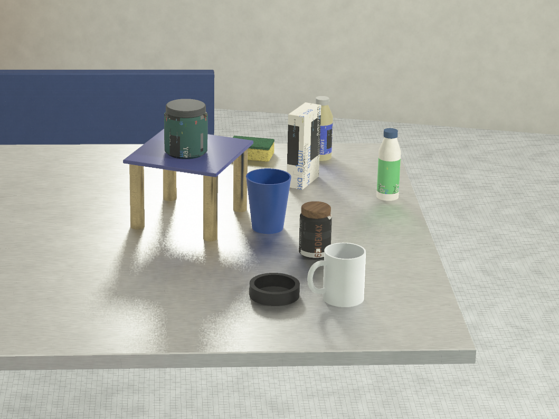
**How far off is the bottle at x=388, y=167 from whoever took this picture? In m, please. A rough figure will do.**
3.4 meters

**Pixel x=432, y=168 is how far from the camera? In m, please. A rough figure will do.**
5.3 meters

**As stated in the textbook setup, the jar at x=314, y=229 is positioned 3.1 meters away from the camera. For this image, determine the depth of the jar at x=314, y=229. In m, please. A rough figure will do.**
3.1 meters

